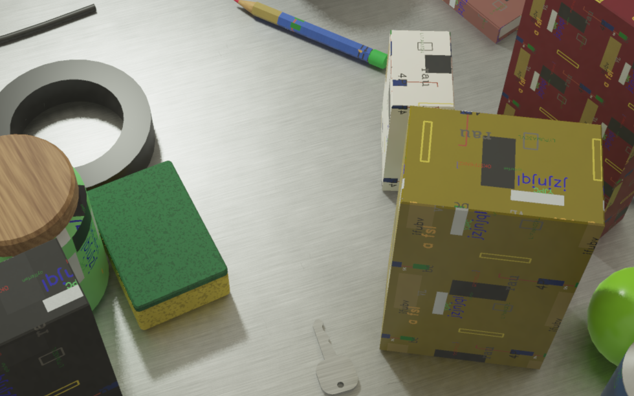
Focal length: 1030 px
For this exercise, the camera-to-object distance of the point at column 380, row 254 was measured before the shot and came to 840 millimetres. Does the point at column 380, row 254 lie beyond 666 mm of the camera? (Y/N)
Y
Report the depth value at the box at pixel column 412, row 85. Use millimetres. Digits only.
793
